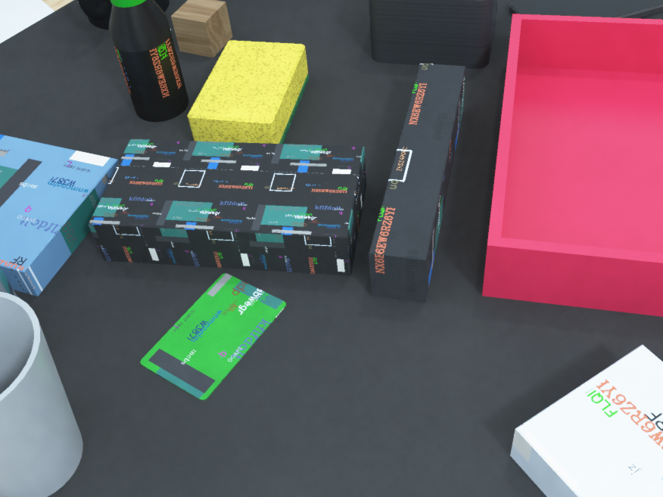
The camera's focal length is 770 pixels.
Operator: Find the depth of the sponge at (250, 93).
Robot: 60.3cm
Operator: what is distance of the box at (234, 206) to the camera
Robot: 51.2cm
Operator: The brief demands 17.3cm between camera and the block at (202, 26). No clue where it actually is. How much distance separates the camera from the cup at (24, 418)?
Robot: 36.6cm
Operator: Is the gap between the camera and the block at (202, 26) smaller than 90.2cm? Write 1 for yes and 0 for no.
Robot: 1
